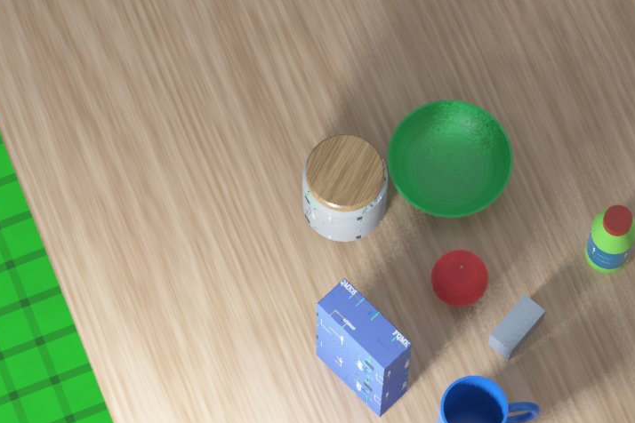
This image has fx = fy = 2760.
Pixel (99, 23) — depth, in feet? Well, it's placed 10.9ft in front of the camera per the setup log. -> 10.9
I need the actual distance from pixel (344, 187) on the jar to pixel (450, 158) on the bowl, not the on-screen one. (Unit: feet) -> 0.6
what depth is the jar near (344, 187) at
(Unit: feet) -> 10.3
